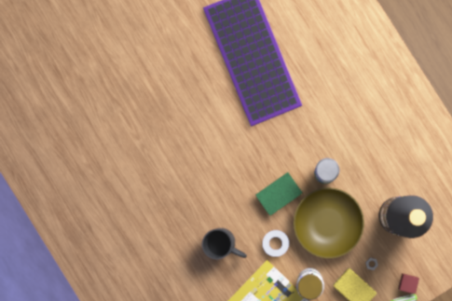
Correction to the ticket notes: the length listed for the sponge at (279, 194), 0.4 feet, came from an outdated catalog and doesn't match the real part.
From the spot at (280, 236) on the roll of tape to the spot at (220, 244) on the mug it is 0.5 feet.
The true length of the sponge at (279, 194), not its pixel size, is 0.3 feet.
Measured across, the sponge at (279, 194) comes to 0.2 feet.
